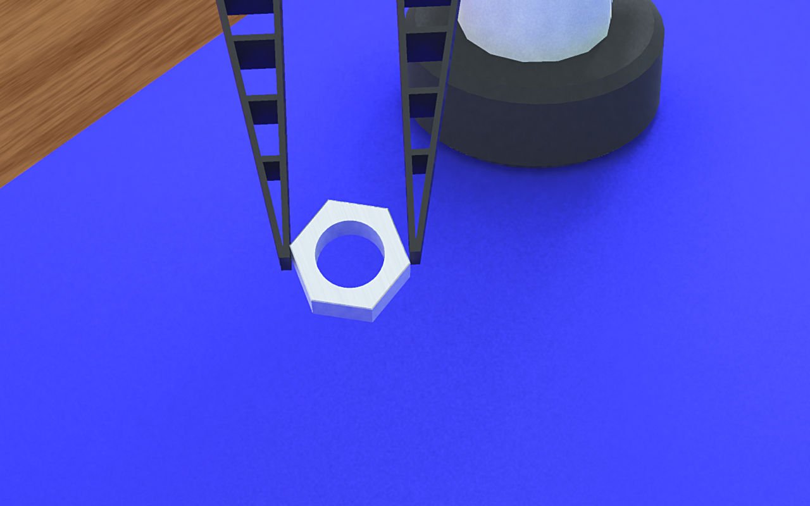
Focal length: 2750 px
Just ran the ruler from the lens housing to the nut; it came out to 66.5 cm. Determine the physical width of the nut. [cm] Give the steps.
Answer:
Depth = 66.5 cm (as stated)
Endpoints: (300, 281), (401, 240)
Span in pixels = sqrt((401 - 300)^2 + (281 - 240)^2) = 109 px
Actual span = depth * span in pixels / focal length = 66.5 * 109 / 2750 = 2.6 cm
